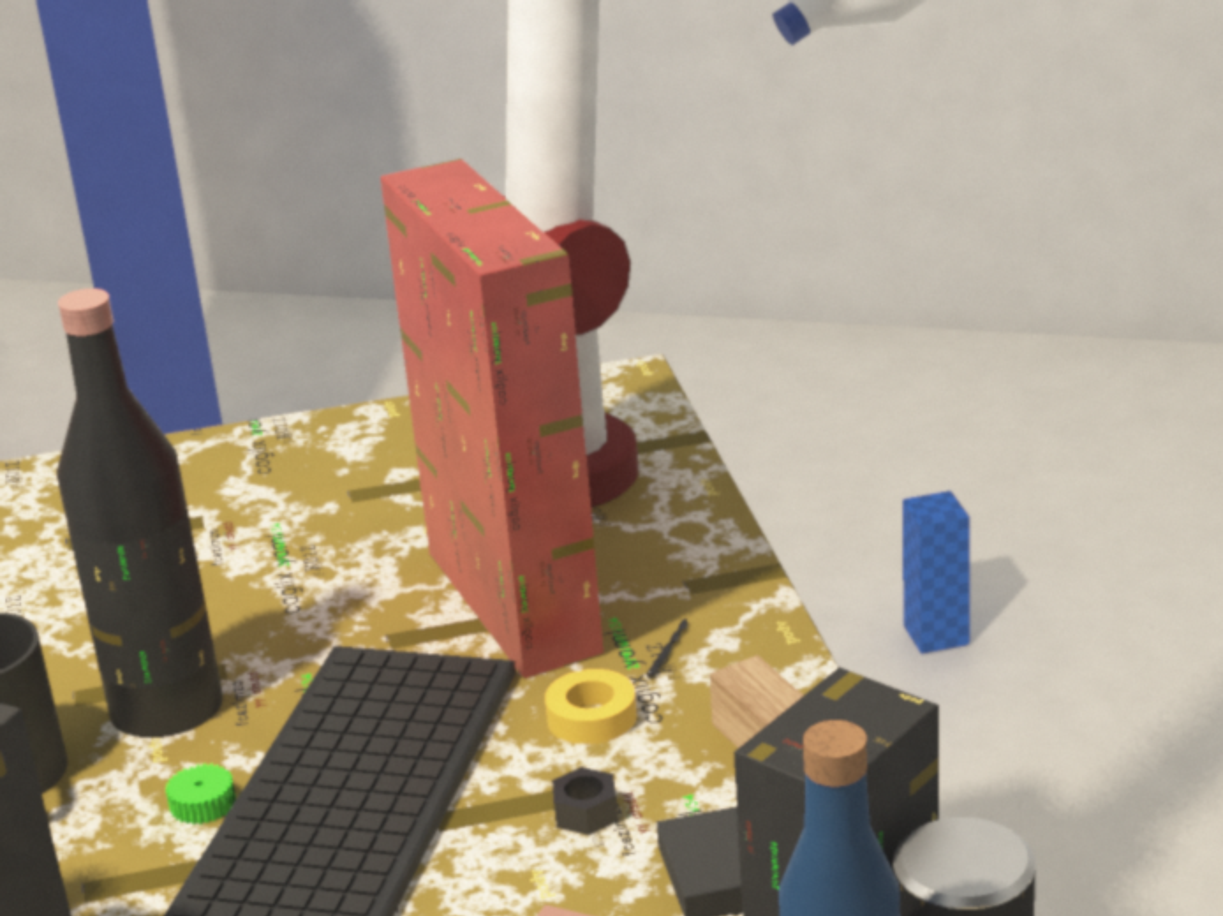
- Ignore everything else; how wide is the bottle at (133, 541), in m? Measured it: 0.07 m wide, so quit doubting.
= 0.07
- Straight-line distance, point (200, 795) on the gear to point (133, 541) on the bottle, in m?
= 0.16
